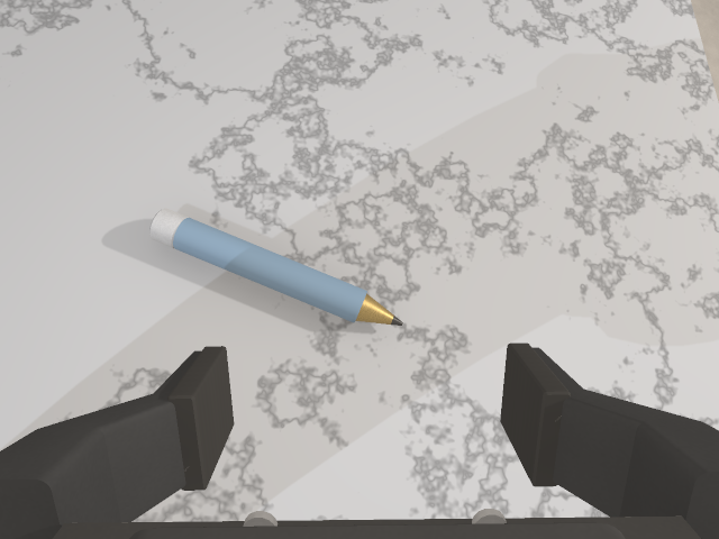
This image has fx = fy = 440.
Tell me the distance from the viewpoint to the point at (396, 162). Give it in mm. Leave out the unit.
277

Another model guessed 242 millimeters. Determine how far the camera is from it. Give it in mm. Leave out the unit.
277

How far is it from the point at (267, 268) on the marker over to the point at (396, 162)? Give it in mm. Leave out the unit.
107

